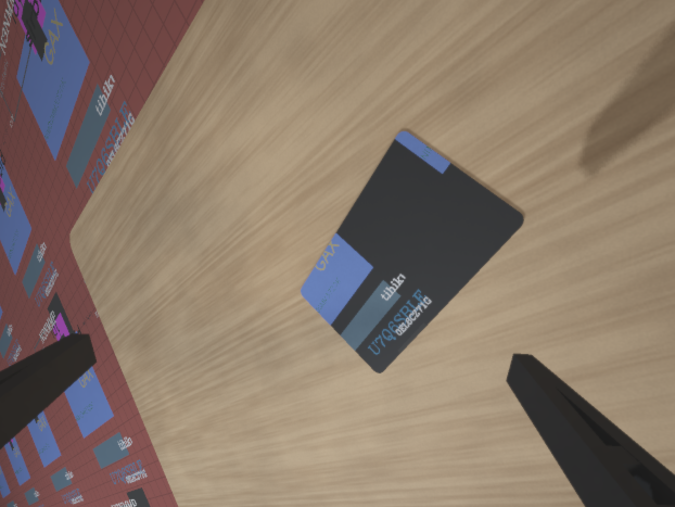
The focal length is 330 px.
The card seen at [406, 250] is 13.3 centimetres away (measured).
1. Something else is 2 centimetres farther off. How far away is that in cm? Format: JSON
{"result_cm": 15.3}
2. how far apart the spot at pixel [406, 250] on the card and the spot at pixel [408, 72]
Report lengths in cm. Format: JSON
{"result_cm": 6.6}
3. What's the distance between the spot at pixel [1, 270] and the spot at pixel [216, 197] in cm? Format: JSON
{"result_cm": 45.2}
